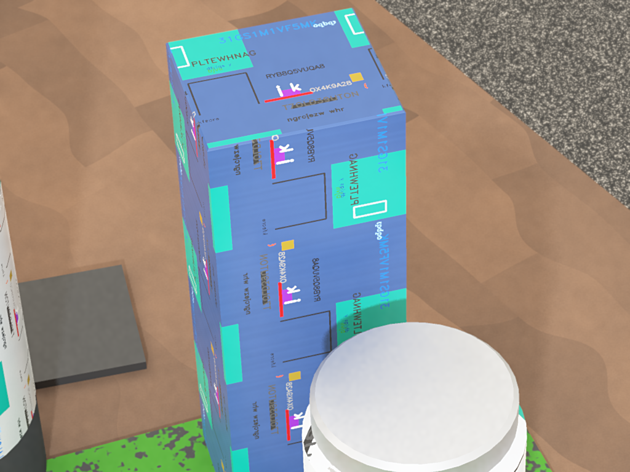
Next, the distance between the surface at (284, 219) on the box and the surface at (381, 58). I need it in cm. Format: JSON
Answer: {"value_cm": 37.6}
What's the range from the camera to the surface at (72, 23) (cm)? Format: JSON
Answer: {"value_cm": 117.3}
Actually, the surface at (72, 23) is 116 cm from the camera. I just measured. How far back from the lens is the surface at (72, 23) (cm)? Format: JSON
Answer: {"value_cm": 116}
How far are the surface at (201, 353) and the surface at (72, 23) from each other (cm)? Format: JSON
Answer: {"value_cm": 34}
